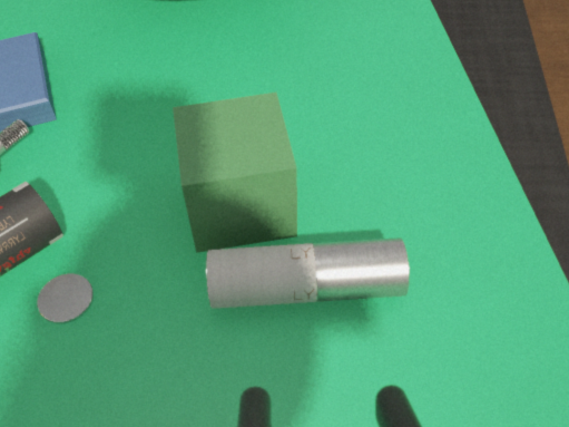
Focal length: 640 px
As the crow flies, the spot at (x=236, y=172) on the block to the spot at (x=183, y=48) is 134 mm.
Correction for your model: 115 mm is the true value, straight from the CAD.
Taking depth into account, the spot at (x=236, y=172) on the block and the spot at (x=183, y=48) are 115 mm apart.
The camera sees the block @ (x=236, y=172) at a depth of 191 mm.
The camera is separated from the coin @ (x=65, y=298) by 204 mm.
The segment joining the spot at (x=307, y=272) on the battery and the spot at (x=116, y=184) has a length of 87 mm.
